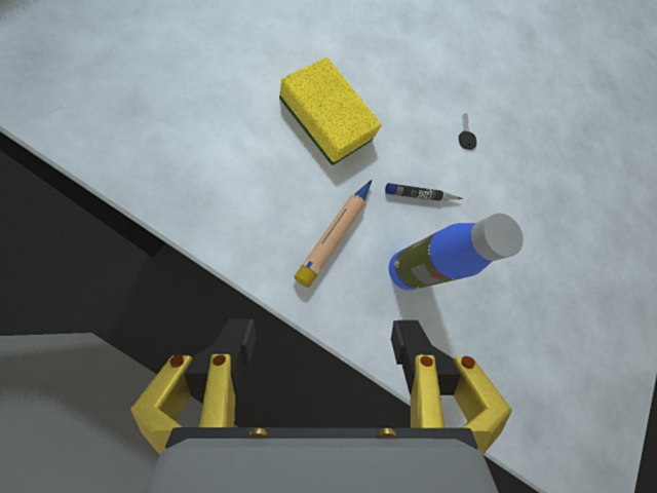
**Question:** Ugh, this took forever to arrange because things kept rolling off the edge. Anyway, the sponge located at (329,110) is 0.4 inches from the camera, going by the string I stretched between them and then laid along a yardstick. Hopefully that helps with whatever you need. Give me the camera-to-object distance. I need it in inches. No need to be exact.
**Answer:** About 13 inches, going by the photo. Is 0.4 inches a typo?

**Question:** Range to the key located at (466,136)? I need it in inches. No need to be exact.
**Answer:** around 16 inches

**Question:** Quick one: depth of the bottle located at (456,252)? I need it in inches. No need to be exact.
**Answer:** around 9 inches

